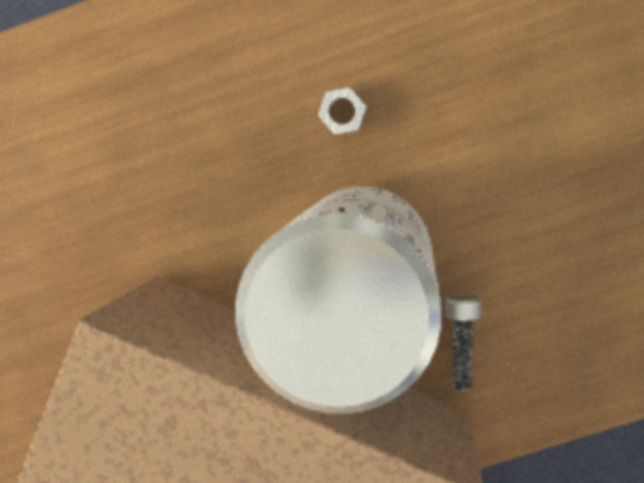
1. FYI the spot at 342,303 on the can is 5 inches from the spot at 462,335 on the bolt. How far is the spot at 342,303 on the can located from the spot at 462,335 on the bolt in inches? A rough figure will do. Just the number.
5
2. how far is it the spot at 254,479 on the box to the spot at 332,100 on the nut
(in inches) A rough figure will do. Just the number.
7
